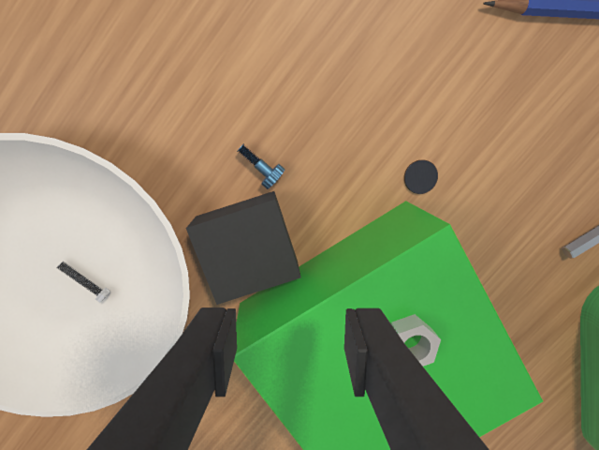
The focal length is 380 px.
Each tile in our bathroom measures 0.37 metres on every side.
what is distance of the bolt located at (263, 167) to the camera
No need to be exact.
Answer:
0.2 metres
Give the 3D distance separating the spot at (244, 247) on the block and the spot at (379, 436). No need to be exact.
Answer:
0.11 metres
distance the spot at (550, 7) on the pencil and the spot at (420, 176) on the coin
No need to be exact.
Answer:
0.1 metres
